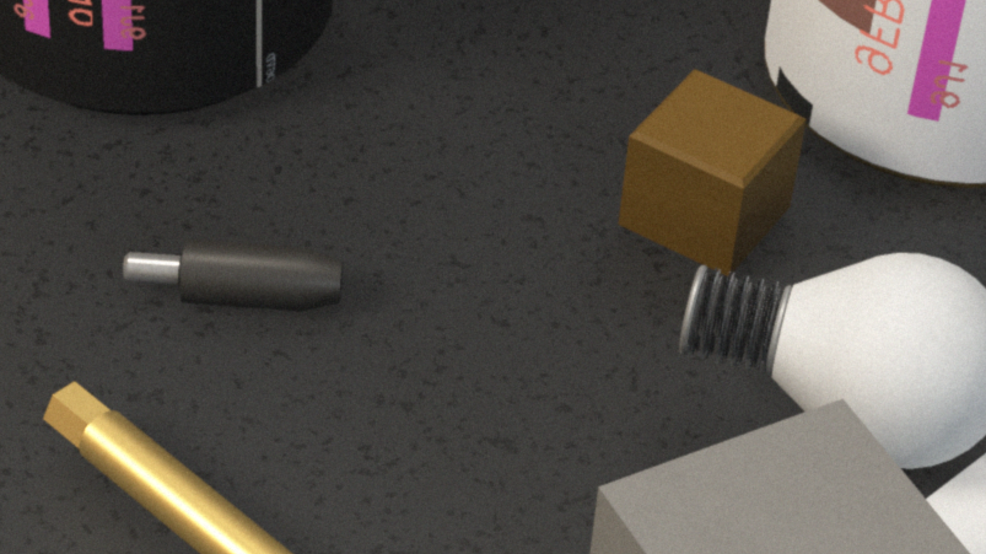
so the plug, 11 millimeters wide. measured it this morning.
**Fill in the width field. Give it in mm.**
11 millimeters

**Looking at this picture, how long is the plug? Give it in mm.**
39 millimeters

